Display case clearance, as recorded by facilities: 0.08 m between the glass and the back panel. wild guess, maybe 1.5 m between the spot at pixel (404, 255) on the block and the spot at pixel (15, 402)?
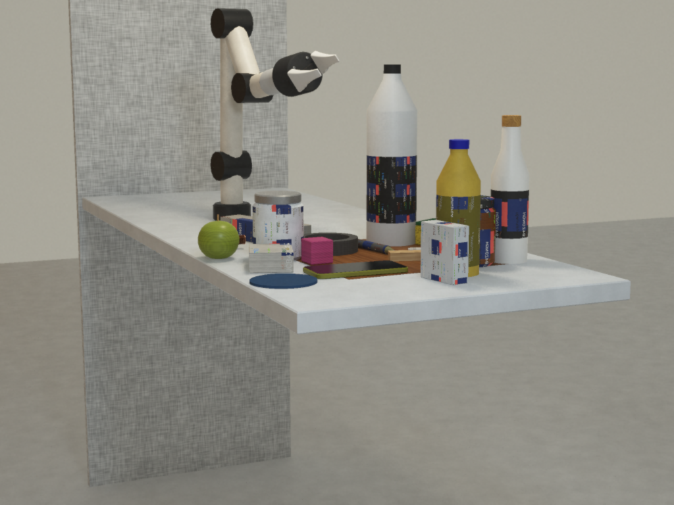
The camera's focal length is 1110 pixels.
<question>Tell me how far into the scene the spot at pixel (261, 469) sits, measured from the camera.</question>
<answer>Estimated at 2.91 m.</answer>
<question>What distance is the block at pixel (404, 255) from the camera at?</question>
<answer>About 1.78 m.</answer>
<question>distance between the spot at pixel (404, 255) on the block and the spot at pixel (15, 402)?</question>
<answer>Around 2.11 m.</answer>
